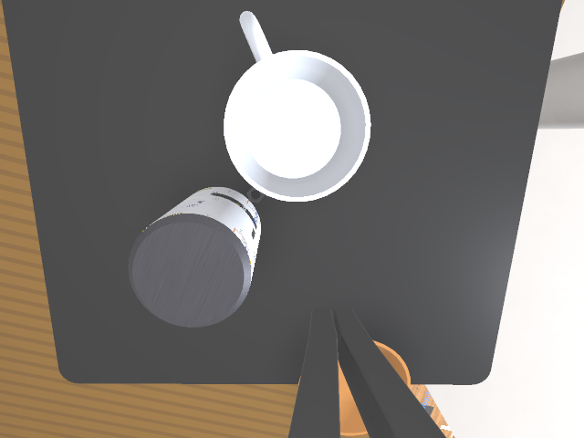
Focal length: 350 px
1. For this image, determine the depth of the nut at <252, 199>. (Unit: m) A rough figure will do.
~0.3 meters
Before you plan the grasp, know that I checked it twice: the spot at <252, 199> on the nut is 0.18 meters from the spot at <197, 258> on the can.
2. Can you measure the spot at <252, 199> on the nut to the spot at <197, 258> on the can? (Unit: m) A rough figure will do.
0.18 meters
